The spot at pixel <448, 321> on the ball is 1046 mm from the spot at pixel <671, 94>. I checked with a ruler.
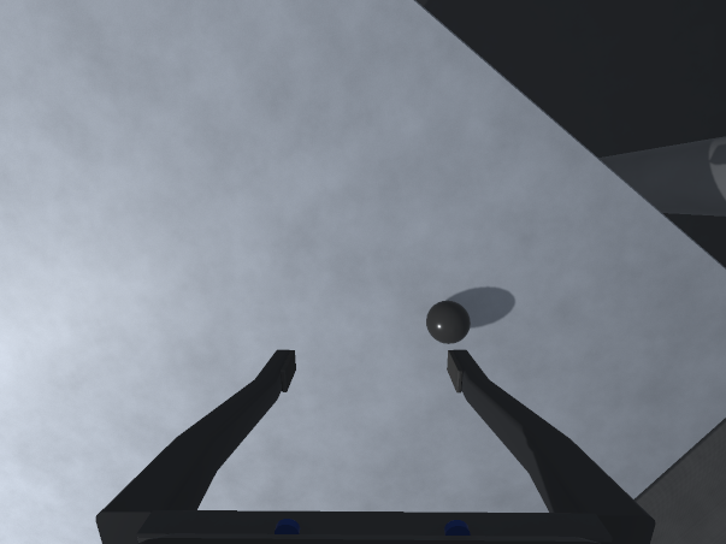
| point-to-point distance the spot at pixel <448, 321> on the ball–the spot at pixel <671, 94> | 1046 mm |
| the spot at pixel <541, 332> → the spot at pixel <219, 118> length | 271 mm |
